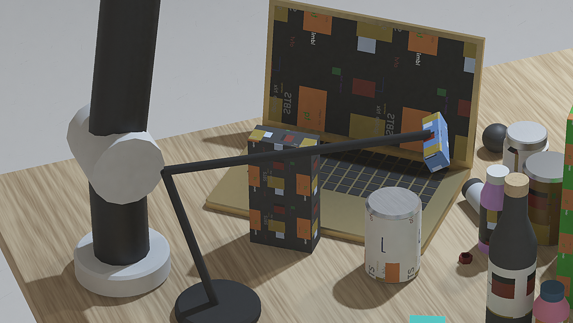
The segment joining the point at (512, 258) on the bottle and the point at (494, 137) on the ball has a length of 1.4 feet.
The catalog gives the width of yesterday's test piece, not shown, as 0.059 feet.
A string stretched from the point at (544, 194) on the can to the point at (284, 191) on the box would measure 1.1 feet.
